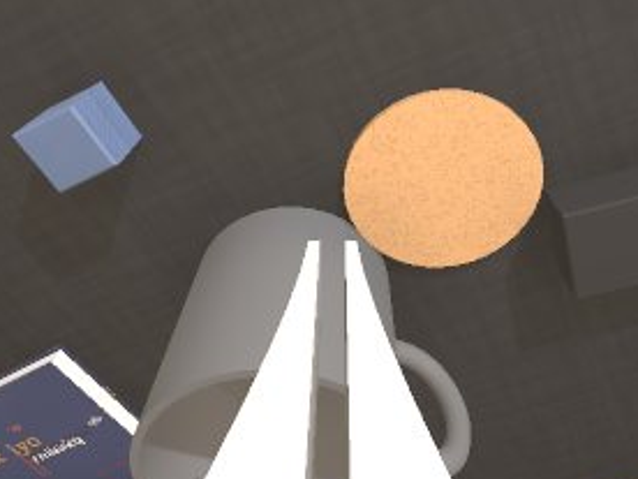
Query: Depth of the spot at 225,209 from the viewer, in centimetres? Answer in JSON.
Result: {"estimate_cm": 24.2}
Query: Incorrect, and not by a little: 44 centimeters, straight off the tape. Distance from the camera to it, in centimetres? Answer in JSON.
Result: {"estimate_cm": 44}
